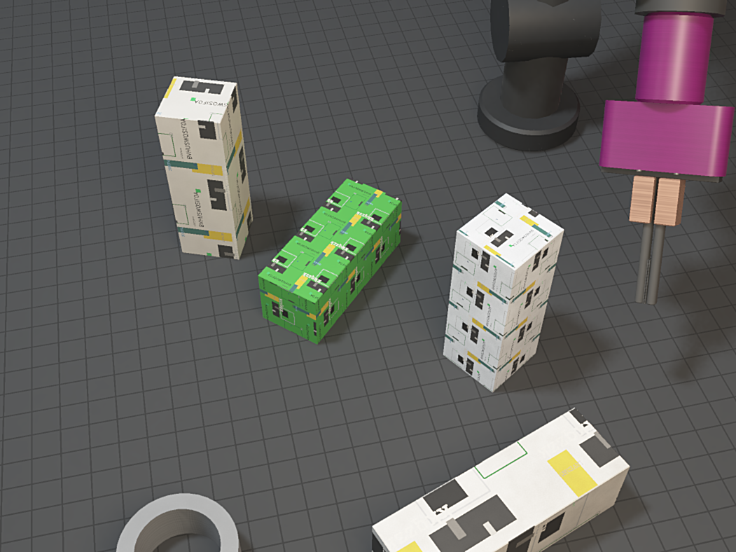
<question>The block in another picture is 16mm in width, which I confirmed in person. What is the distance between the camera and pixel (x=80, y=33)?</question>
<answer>Roughly 1427mm.</answer>
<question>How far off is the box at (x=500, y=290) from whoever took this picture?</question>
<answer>Roughly 890mm.</answer>
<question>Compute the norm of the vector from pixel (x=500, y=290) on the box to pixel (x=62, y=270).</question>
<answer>Roughly 531mm.</answer>
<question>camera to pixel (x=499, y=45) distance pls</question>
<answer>Roughly 1180mm.</answer>
